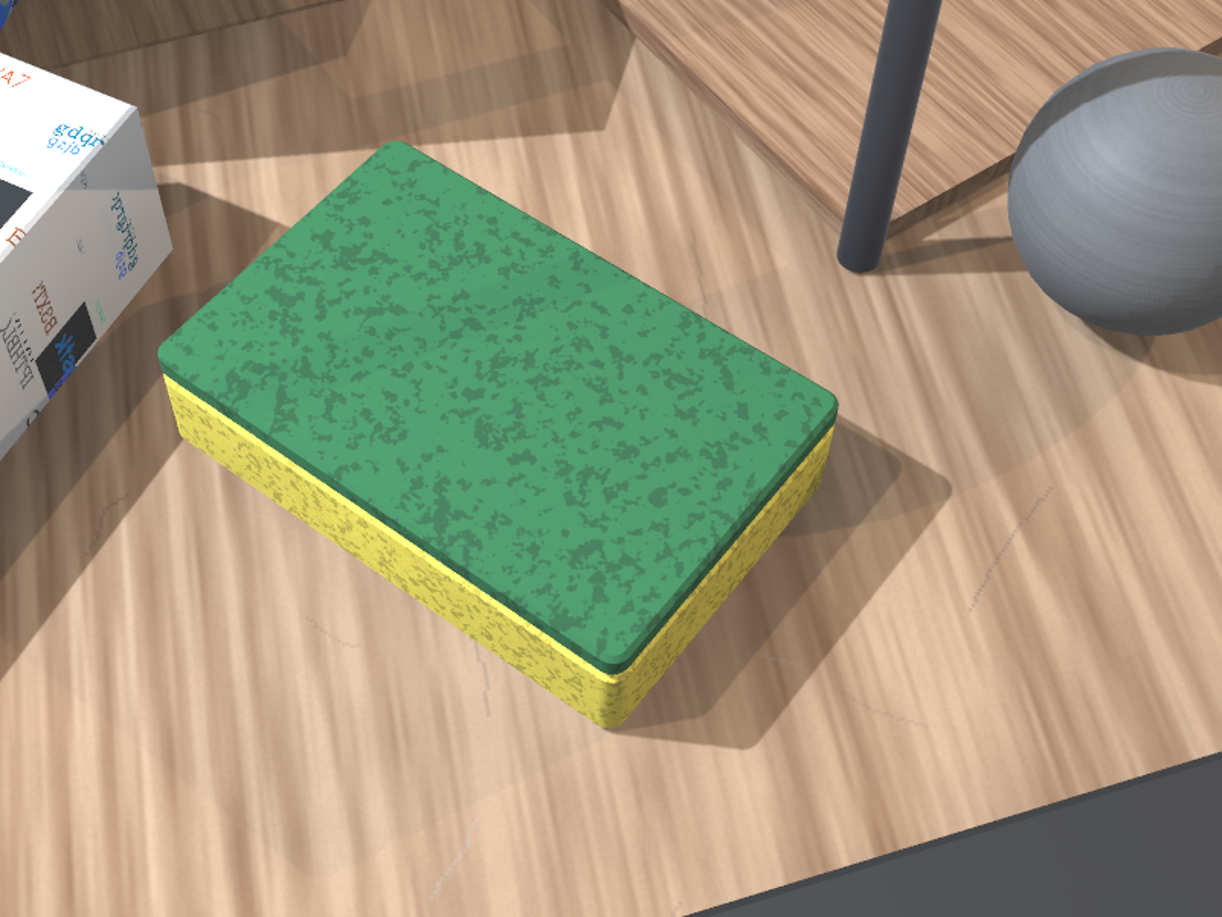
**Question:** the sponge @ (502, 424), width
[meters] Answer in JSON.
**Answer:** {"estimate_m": 0.076}

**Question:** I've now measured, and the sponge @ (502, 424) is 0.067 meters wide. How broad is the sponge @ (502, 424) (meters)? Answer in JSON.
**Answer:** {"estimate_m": 0.067}

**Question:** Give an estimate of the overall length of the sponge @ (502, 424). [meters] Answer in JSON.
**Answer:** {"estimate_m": 0.1}

